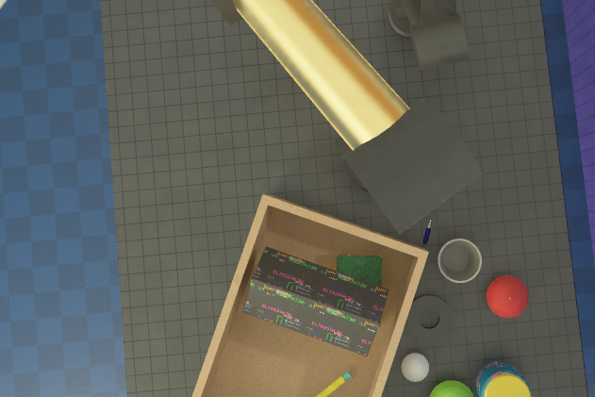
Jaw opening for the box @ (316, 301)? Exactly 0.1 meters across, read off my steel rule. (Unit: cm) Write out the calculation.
Physical span = 10.0 cm (given)
No estimate is needed, so the answer is 10.0 cm.
